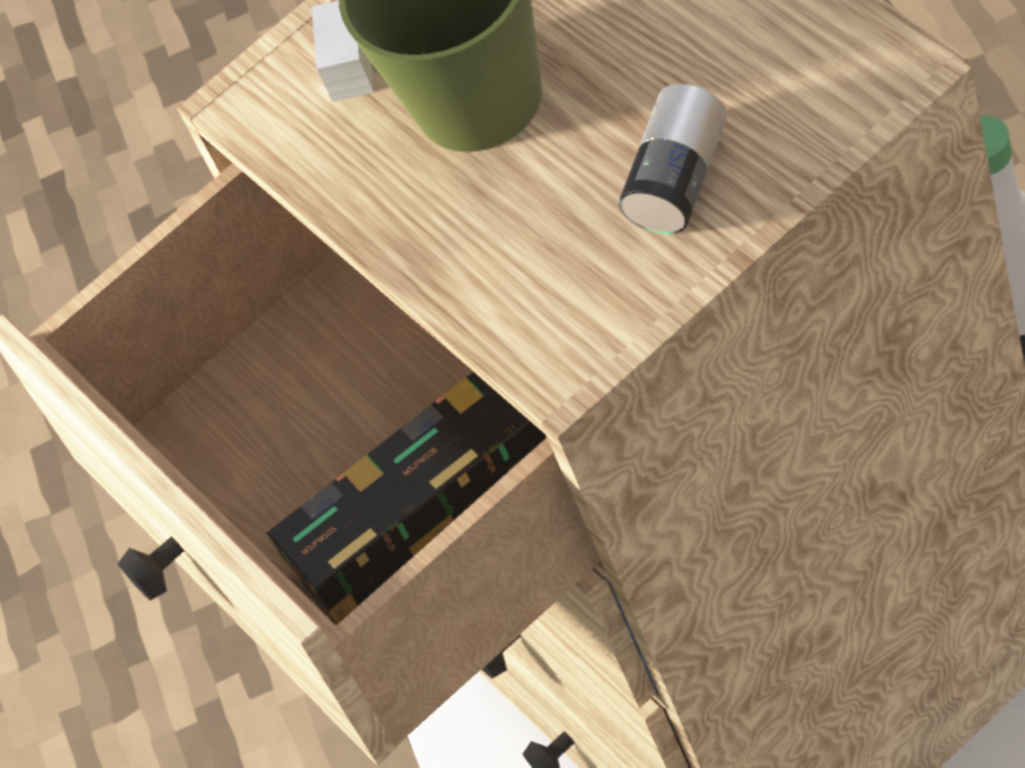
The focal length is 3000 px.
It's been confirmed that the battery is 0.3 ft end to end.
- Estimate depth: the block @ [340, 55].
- 6.4 ft.
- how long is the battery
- 0.3 ft.
